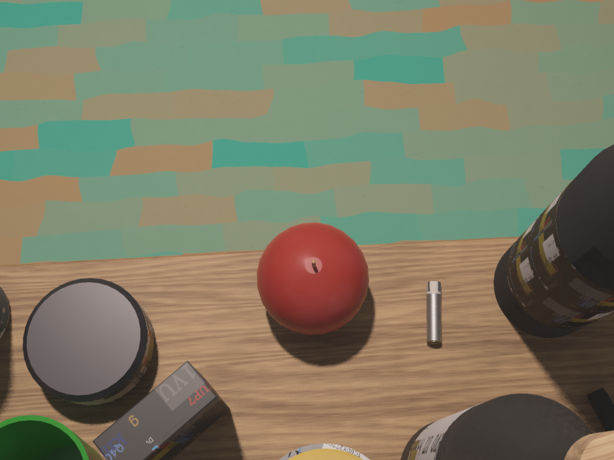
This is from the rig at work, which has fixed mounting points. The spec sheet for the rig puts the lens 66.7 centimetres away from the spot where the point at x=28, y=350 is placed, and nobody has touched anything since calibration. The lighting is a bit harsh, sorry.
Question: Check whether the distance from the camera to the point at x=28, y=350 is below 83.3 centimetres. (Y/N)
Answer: Y.

